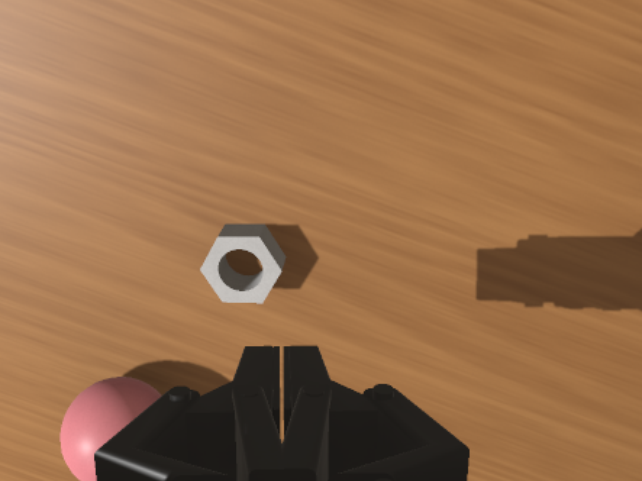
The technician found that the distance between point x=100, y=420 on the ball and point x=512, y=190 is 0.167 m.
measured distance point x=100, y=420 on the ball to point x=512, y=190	0.167 m
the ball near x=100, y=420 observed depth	0.228 m
